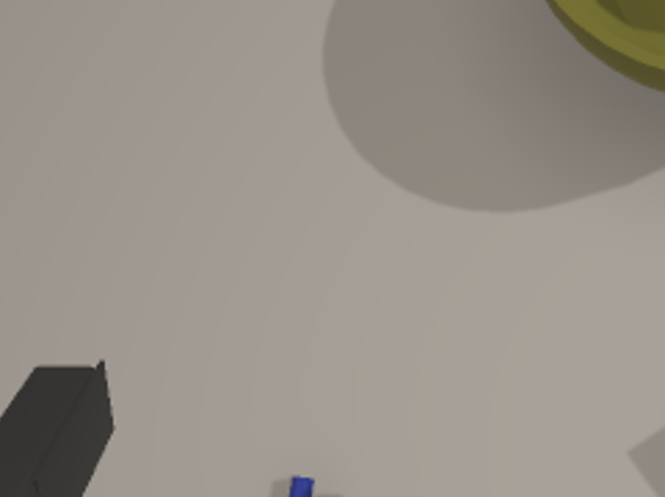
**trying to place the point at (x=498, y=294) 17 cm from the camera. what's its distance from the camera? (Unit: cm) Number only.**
20.6

